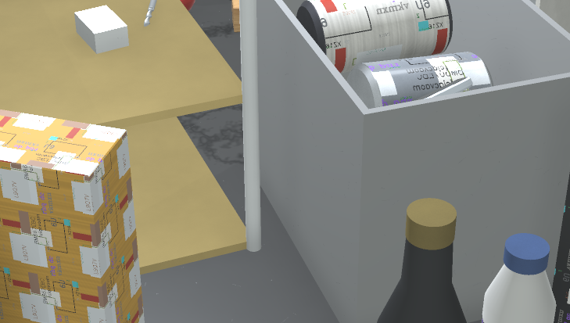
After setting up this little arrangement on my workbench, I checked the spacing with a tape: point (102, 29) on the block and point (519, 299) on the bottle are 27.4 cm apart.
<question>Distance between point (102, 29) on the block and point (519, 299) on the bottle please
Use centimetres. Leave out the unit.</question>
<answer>27.4</answer>
